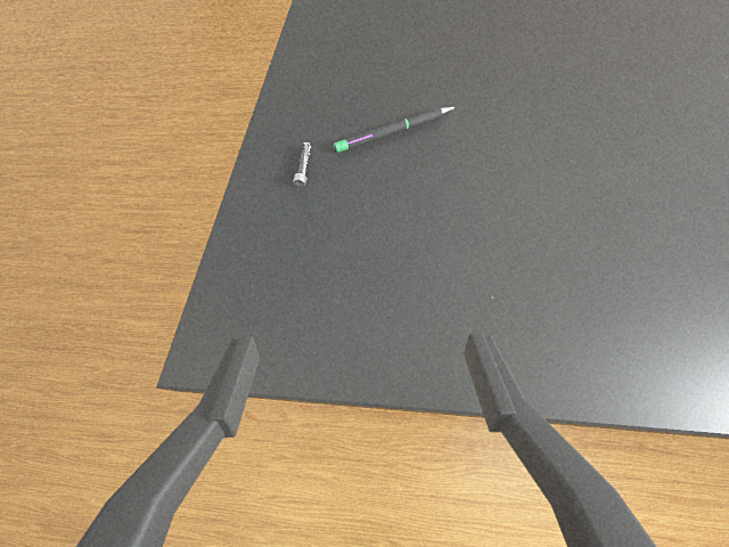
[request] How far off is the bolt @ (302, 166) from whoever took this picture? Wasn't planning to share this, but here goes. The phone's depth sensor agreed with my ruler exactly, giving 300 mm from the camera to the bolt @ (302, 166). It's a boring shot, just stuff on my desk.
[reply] 300 mm
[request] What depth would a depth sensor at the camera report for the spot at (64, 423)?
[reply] 1035 mm
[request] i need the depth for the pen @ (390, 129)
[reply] 315 mm
